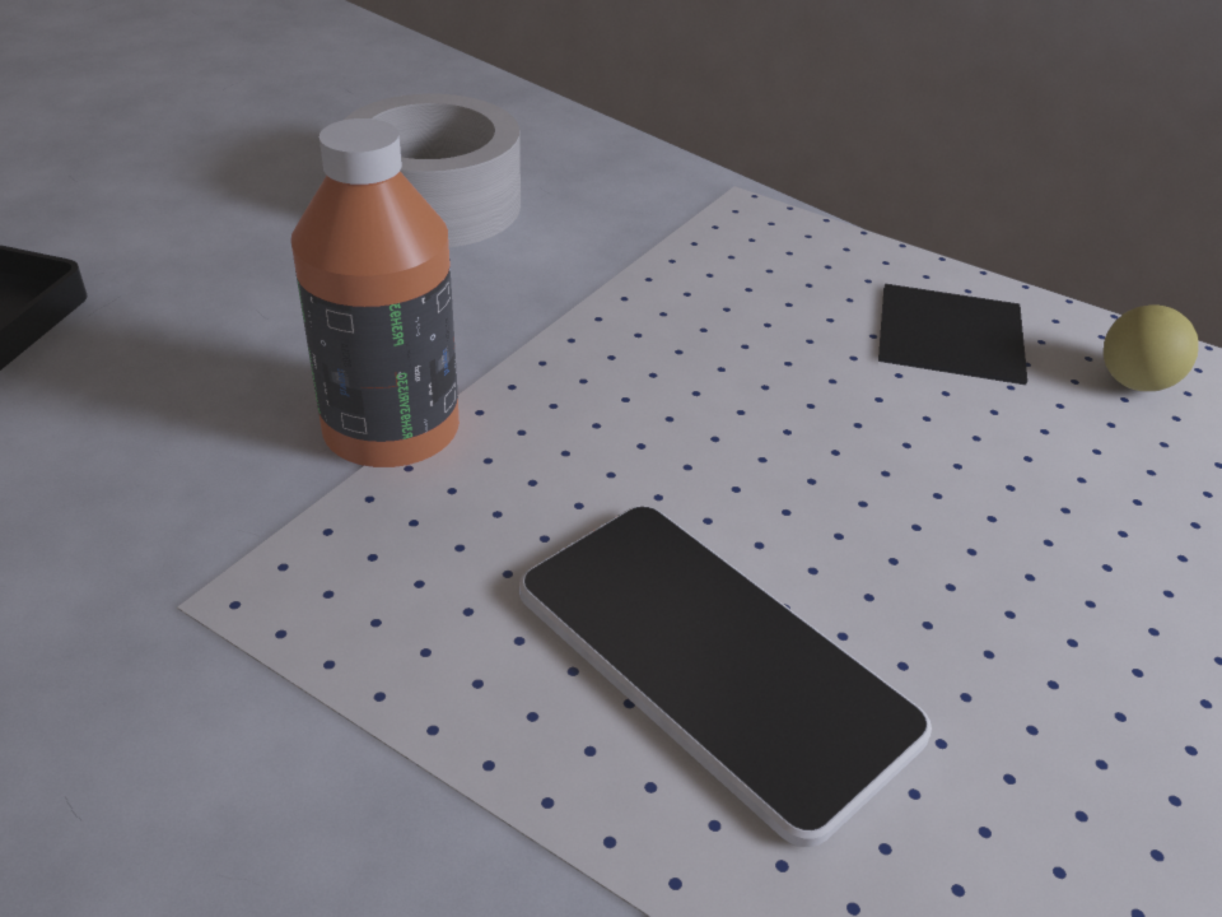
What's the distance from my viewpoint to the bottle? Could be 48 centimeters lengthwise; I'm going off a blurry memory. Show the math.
Actual span ≈ 14.8 cm
Edges: (351, 118), (404, 465)
Span in the image = √((404 − 351)² + (465 − 118)²) = 351 px
Focal length ≈ 1120 px
Depth = focal length × actual span ÷ span in the image = 1120 × 14.8 ÷ 351 = 47.2 cm
